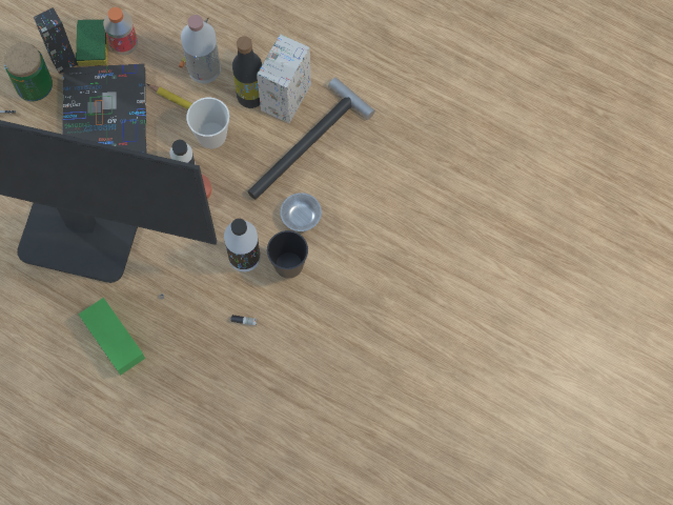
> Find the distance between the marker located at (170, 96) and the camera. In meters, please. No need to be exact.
Close to 2.9 meters.
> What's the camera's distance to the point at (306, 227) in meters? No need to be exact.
Depth: 2.8 meters.
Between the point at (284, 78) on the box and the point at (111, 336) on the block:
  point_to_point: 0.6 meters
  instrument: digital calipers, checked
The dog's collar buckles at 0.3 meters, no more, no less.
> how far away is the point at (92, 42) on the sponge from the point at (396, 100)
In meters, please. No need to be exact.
0.6 meters
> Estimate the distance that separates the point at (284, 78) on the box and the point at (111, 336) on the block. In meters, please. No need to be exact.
It's 0.6 meters.
